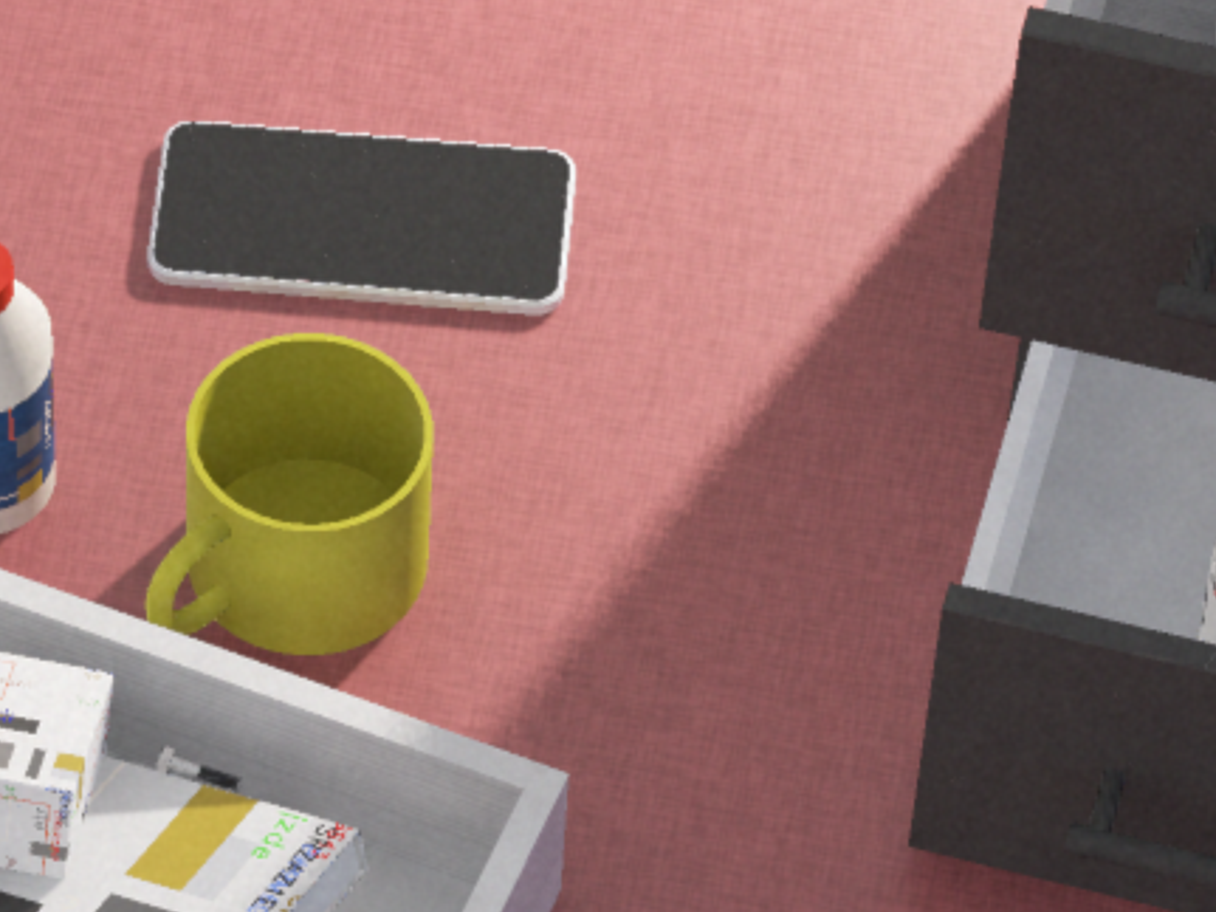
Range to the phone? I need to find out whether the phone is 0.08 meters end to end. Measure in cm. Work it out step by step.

True size ≈ 15.9 cm
Opposite edges: (155, 200), (568, 234)
Size in the image = √((568 - 155)² + (234 - 200)²) = 414 px
Focal length ≈ 7260 px
Depth = focal length × true size / size in the image = 7260 × 15.9 / 414 = 278.8 cm
